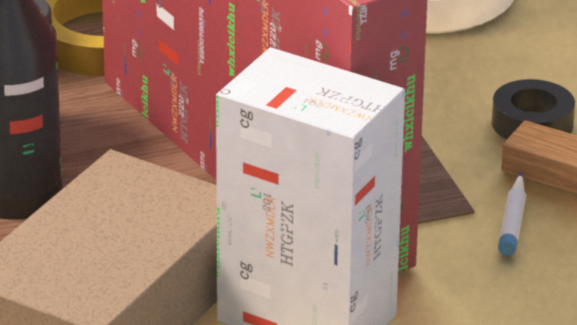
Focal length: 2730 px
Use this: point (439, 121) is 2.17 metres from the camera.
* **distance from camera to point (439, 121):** 2.17 metres
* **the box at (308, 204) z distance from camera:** 1.85 metres
